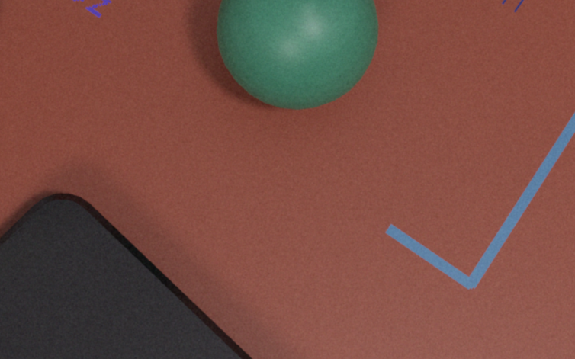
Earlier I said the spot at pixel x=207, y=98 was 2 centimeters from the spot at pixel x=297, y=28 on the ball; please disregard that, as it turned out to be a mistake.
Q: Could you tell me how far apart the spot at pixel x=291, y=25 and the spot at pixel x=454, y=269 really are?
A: 7.8 centimeters
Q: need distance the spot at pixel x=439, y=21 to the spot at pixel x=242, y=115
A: 5.9 centimeters
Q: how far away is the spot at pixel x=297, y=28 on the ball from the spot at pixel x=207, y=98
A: 4.4 centimeters
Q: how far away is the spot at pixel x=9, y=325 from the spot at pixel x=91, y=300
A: 2 centimeters
